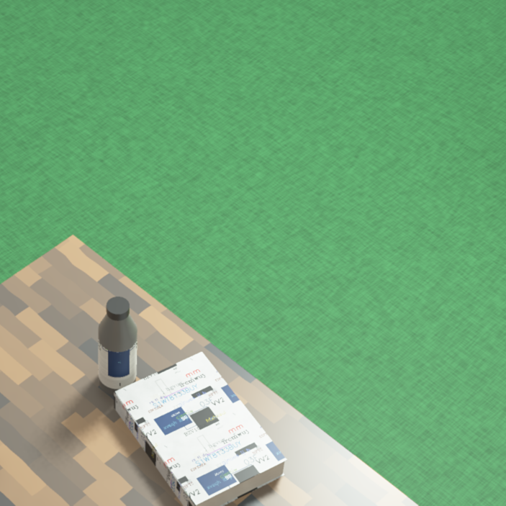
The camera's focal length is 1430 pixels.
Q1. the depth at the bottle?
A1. 1.86 m

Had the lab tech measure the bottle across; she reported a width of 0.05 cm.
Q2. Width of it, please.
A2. Roughly 0.05 m. The 0.05 cm figure must have the wrong number or unit.

